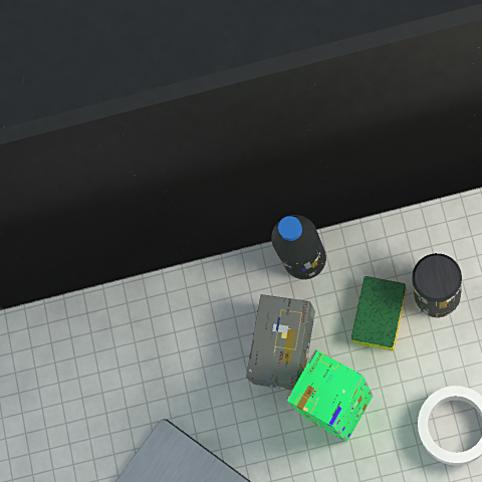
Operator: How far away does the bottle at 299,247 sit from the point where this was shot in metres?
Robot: about 1.65 m
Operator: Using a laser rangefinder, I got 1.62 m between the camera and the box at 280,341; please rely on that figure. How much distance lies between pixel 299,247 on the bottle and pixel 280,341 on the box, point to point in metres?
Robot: about 0.13 m
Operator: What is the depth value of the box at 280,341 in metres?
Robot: 1.62 m
